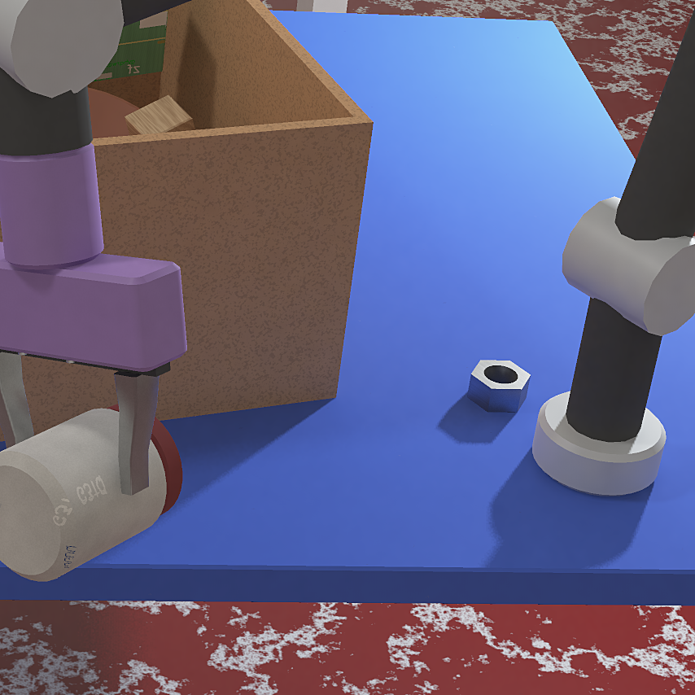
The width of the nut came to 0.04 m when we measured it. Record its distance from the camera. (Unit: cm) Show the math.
Physical size = 4.0 cm (as stated)
Edge pixels: (469, 380), (526, 391)
Size in the image = sqrt((526 - 469)^2 + (391 - 380)^2) = 58 px
Focal length ≈ 1980 px
Distance from the camera = focal length * physical size / size in the image = 1980 * 4.0 / 58 = 136.6 cm
